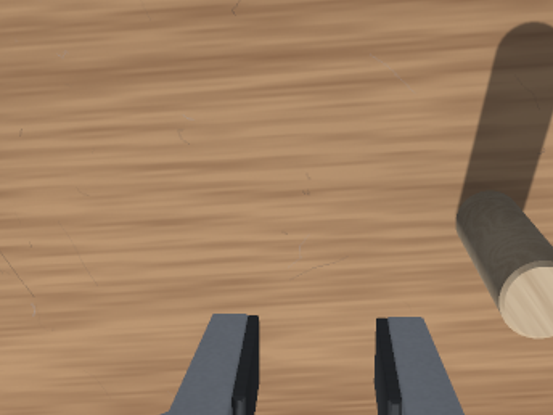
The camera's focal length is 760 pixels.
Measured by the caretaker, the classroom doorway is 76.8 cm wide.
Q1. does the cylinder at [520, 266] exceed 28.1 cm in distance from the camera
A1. Nope.

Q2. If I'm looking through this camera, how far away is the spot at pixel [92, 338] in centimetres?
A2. 29.2 cm, roughly.

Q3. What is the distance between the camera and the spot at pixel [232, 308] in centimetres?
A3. About 28.6 cm from the camera.

